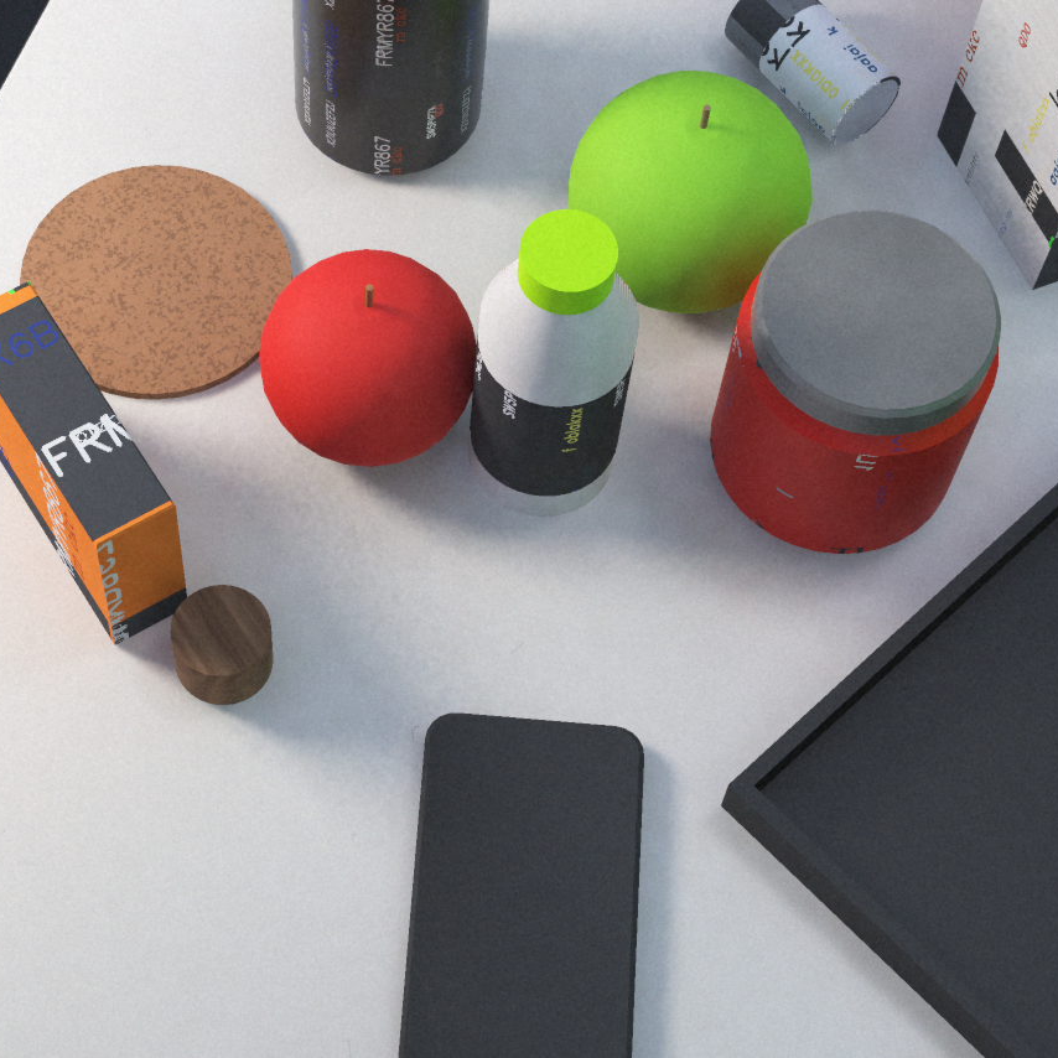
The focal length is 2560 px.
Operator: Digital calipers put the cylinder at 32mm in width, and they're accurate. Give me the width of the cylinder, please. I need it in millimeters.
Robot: 32mm
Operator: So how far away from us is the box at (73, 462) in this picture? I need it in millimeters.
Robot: 802mm
